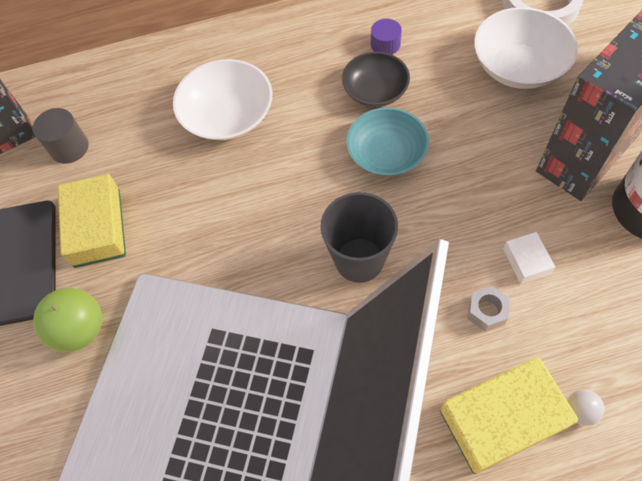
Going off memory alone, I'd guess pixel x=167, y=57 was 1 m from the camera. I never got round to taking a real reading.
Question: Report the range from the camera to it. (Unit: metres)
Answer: 0.865

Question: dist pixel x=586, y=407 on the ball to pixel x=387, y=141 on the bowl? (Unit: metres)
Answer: 0.37

